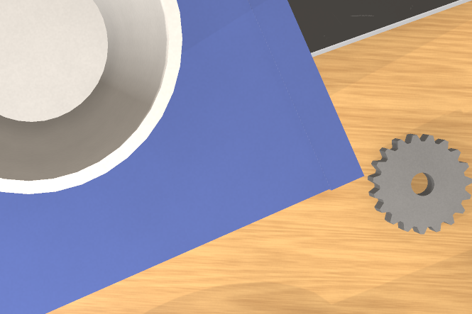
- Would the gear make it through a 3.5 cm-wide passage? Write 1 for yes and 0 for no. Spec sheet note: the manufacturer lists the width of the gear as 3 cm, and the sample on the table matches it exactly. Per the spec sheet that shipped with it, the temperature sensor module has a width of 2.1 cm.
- 1
